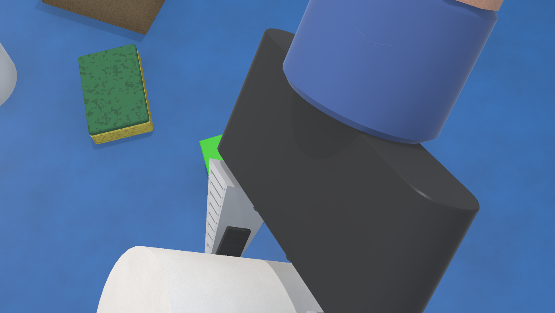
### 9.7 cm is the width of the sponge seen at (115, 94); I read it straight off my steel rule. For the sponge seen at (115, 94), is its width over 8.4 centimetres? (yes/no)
yes

